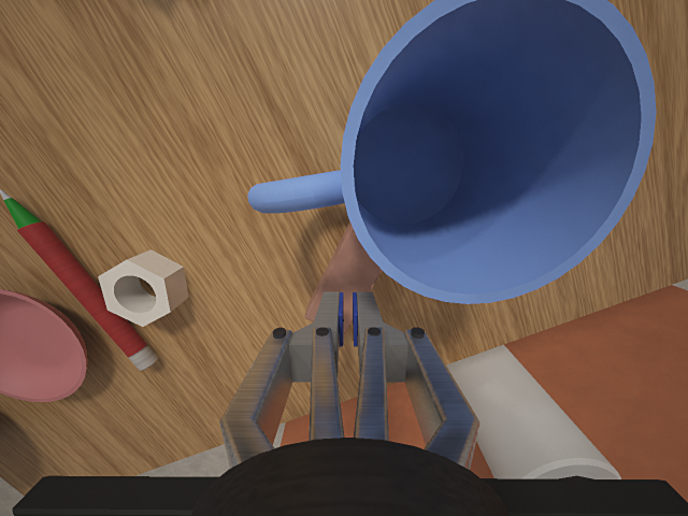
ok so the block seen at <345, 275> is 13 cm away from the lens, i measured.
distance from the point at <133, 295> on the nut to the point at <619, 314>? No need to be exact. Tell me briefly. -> 69 cm
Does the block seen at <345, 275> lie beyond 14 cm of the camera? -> No
